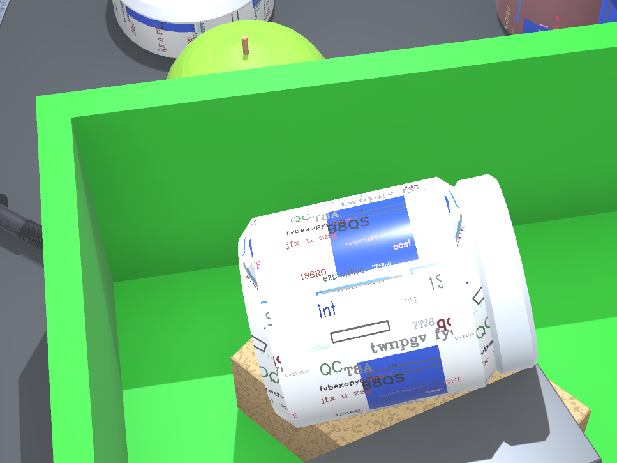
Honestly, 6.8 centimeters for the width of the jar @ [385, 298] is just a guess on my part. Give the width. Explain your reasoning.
Distance from the camera: about 46.6 cm
Opposite edges: (250, 328), (522, 268)
Size in pixels = sqrt((522 - 250)^2 + (328 - 268)^2) = 279 px
Focal length: about 1390 px
Physical size = distance from the camera * size in pixels / focal length = 46.6 * 279 / 1390 = 9.4 cm
